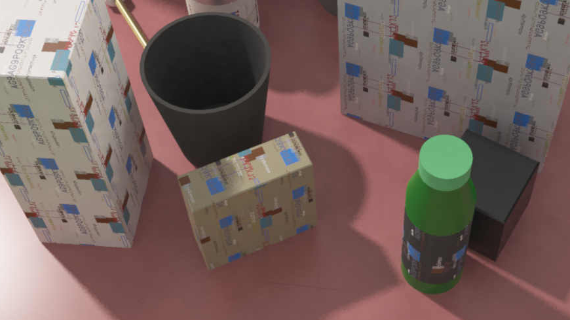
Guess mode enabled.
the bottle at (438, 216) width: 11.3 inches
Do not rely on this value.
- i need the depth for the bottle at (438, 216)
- Roughly 21.7 inches.
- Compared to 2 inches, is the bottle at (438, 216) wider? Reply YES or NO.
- NO
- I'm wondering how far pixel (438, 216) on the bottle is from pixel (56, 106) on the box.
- approx 8.9 inches
